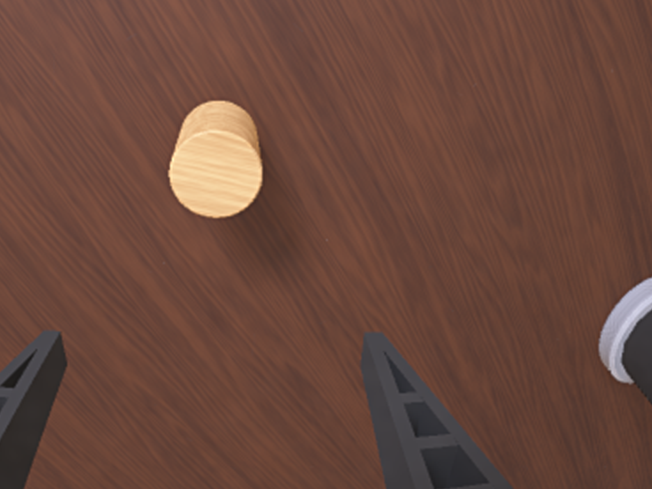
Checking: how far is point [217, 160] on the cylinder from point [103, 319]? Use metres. 0.158 m
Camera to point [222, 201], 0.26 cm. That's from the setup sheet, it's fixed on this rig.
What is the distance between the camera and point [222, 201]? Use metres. I think there's been a mix-up: it looks like 0.256 m, not 0.26 cm.
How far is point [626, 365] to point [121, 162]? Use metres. 0.38 m
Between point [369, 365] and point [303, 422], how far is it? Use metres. 0.298 m
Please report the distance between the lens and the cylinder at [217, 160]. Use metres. 0.247 m
